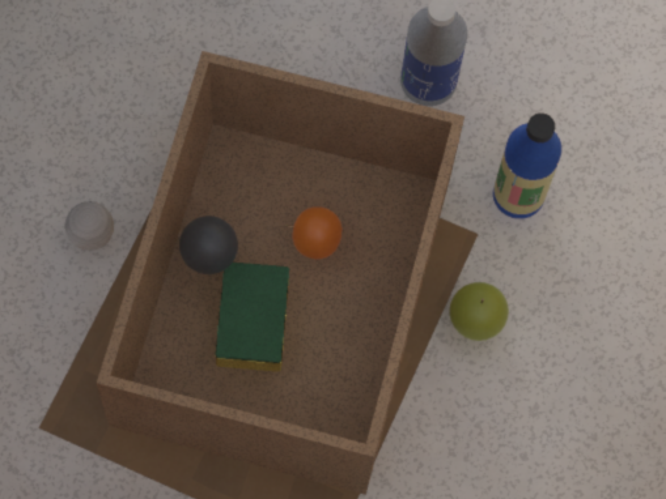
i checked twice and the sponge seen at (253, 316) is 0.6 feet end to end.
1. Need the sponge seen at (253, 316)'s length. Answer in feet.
0.6 feet
